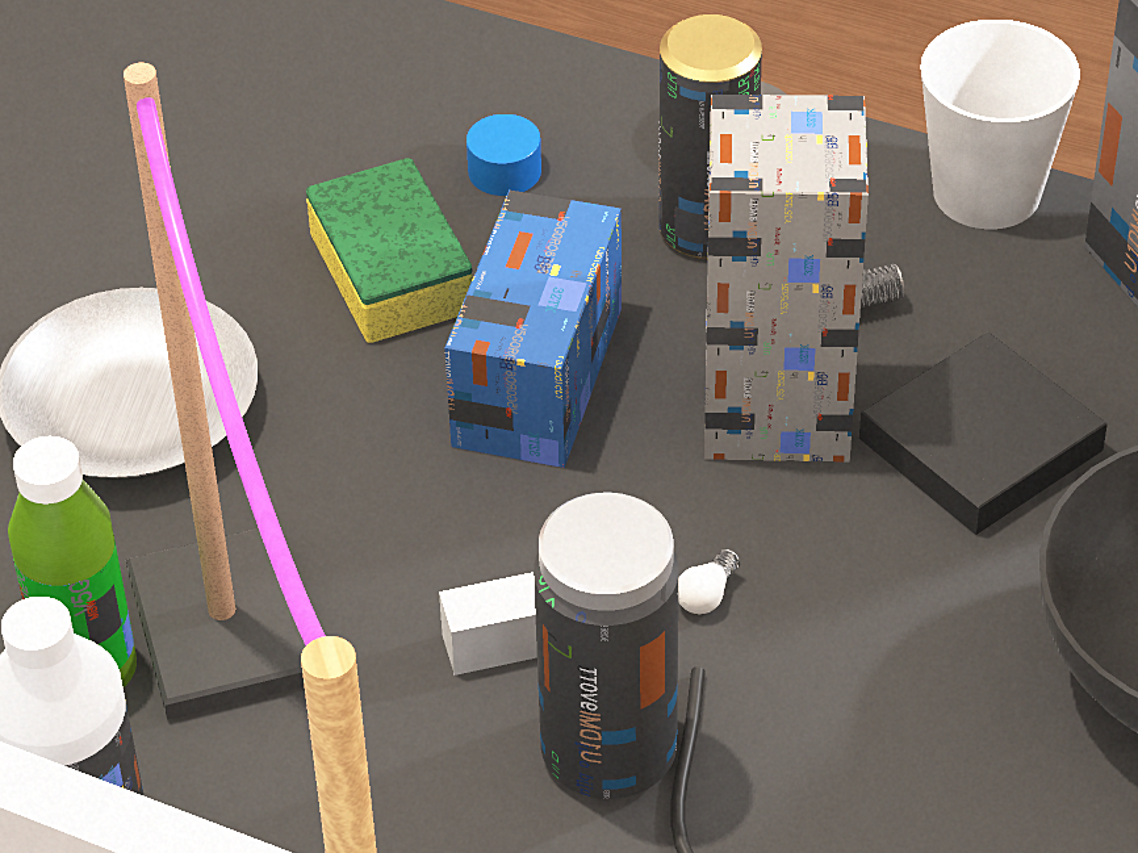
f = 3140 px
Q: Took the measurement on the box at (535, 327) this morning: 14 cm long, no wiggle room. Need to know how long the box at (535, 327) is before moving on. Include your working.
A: True size: about 14.0 cm (your figure)
So the length is 14.0 cm.
